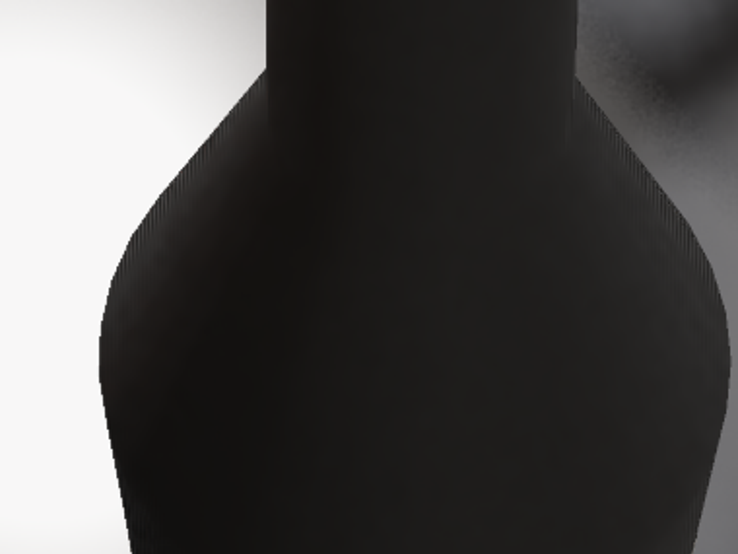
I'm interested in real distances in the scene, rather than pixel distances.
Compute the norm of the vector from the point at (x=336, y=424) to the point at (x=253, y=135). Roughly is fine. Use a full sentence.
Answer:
From the point at (x=336, y=424) to the point at (x=253, y=135) it is 3 cm.
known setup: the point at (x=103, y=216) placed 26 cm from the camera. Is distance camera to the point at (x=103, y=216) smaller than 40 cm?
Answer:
Yes.
